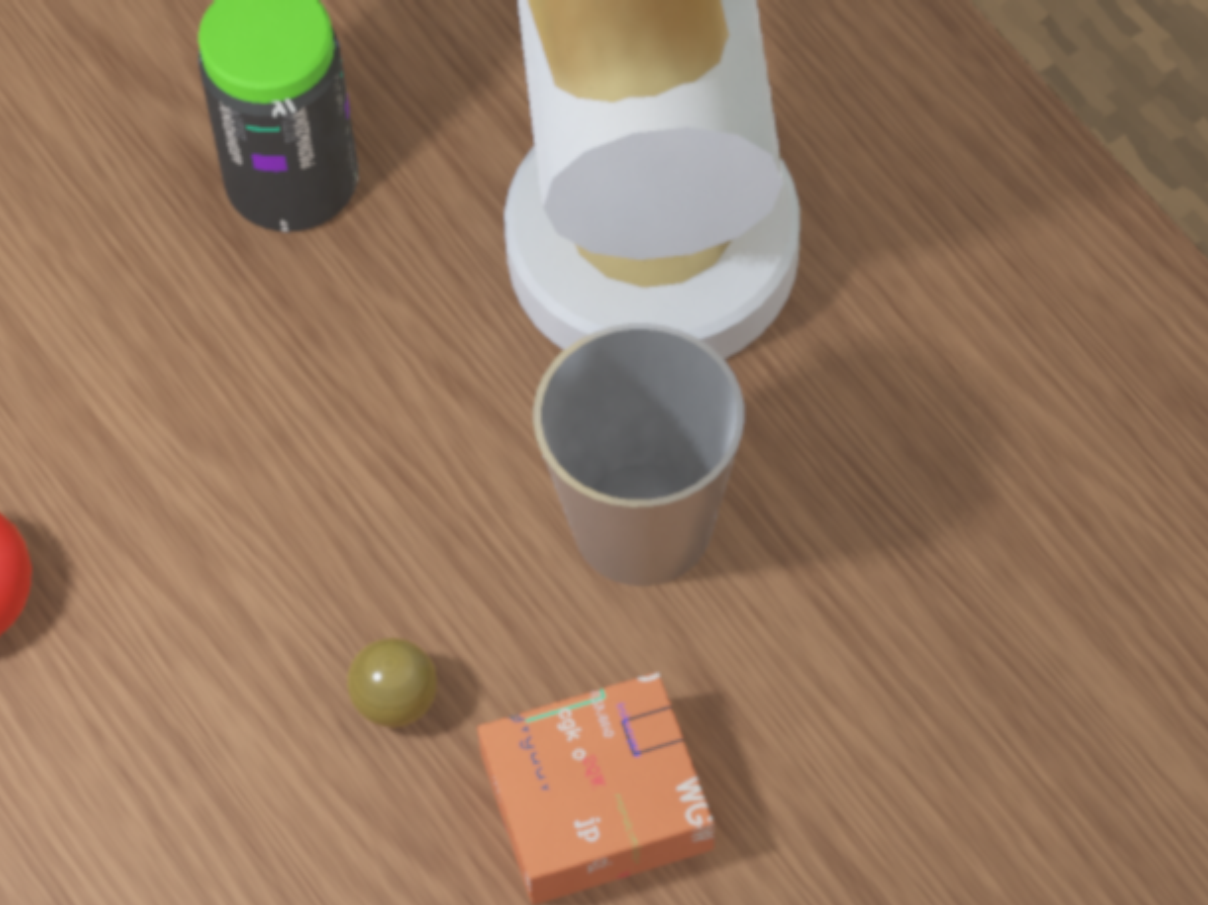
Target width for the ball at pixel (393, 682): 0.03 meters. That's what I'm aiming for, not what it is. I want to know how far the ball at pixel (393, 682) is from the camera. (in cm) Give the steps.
True size: about 3.9 cm
Edge pixels: (347, 682), (436, 682)
Size in the image = 436 - 347 = 89 px
Focal length: about 3820 px
Distance from the camera = focal length * true size / size in the image = 3820 * 3.9 / 89 = 167.4 cm
